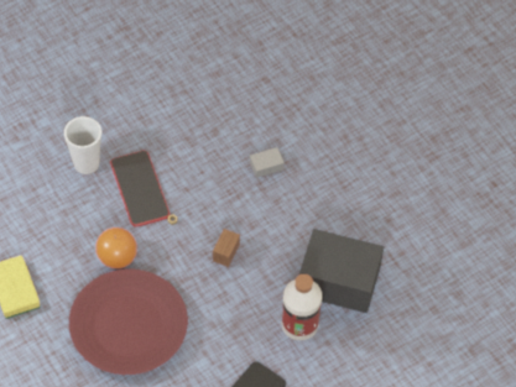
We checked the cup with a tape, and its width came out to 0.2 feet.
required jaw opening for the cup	0.2 feet.
